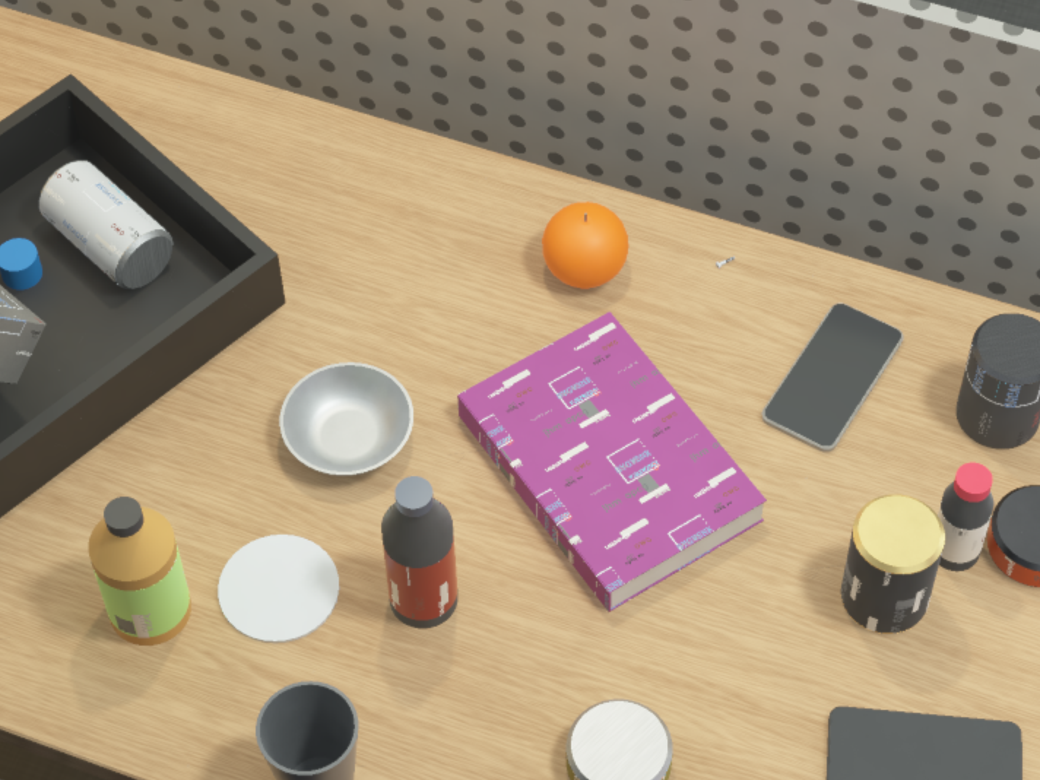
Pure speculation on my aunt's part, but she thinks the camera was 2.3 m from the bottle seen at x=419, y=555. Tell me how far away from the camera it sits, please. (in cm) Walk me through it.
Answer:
Physical span ≈ 5.5 cm
Edge pixels: (384, 554), (453, 549)
Span in the image = √((453 − 384)² + (554 − 549)²) = 69 px
Focal length ≈ 2420 px
Distance = focal length × physical span / span in the image = 2420 × 5.5 / 69 = 192.9 cm
